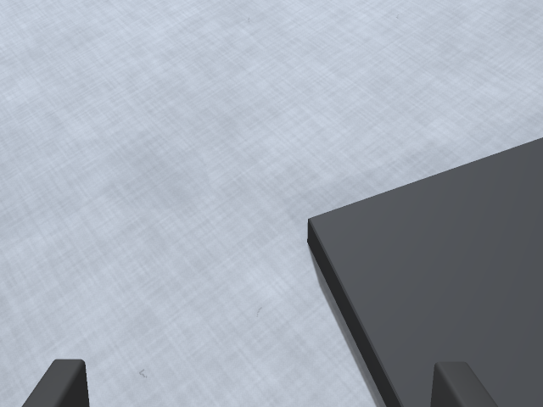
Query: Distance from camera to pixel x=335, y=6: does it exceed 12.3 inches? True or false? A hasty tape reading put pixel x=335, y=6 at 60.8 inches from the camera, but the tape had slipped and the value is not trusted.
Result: true
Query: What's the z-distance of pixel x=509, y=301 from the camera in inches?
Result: 9 inches
